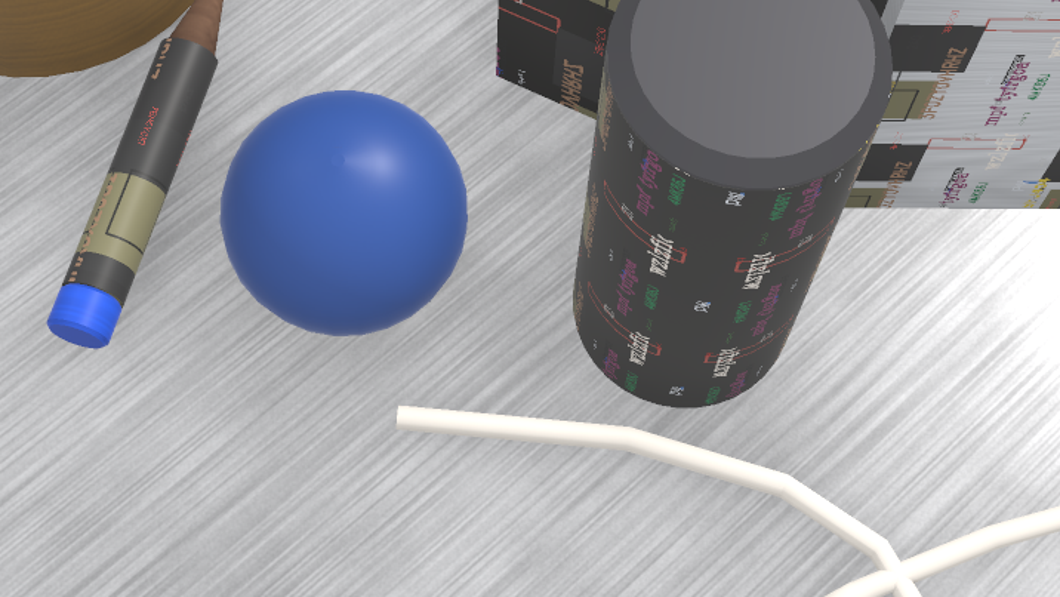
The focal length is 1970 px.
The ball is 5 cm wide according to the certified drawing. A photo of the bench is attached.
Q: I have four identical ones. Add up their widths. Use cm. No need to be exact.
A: 20 cm
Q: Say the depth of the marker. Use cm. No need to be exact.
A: about 43 cm
